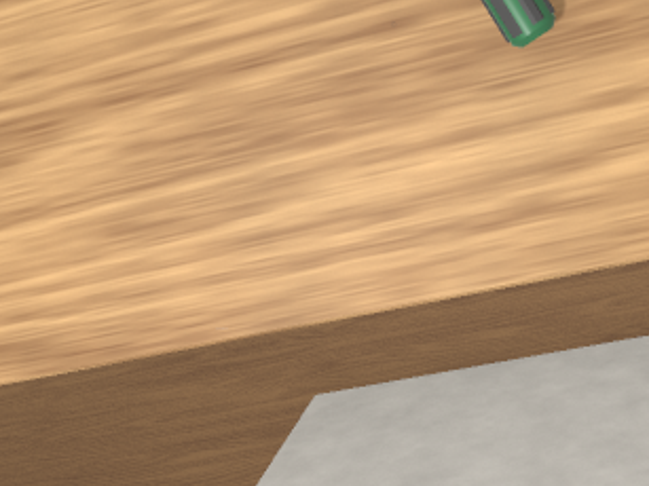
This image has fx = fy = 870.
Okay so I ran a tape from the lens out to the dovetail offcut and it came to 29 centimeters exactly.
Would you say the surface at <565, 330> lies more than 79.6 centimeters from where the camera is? Yes.
